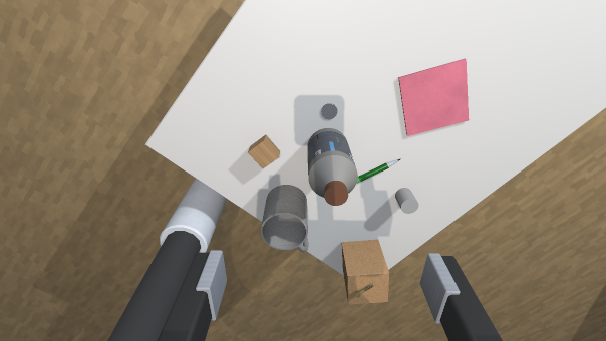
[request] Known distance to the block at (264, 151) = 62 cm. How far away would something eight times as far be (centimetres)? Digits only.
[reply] 496
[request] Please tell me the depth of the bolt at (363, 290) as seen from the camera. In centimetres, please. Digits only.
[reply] 68.4
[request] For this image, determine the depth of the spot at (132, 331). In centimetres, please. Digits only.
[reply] 47.2
